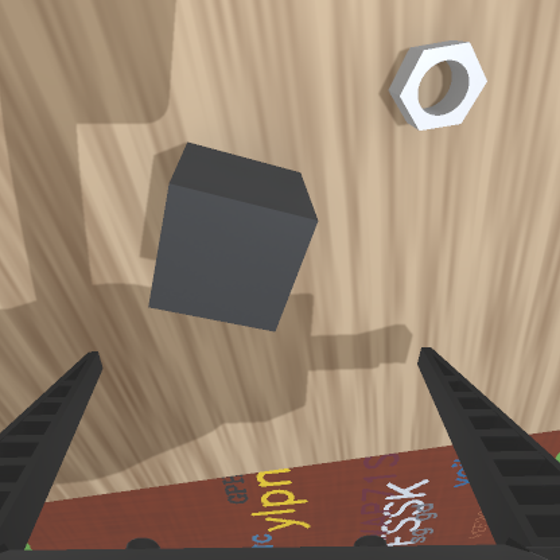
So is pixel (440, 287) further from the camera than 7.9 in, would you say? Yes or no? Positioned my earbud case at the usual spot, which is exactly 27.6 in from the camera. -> no
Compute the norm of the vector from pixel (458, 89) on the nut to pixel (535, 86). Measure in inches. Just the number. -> 0.8
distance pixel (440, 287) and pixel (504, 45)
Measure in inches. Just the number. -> 2.6
